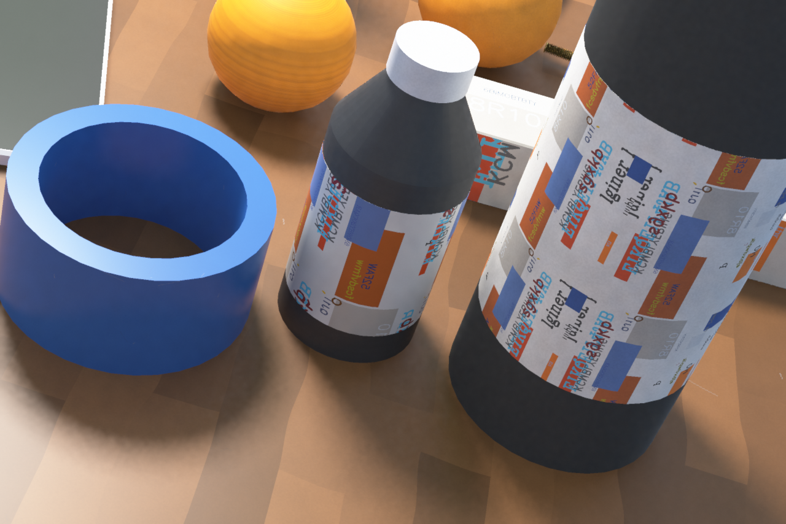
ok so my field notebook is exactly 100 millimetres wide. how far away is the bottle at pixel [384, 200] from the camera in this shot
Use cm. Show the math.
Physical span ~ 5.5 cm
Opposite edges: (316, 167), (460, 215)
Span in pixels = sqrt((460 - 316)**2 + (215 - 167)**2) = 152 px
Focal length ~ 1460 px
Distance from the camera = focal length * physical span / span in pixels = 1460 * 5.5 / 152 = 52.8 cm
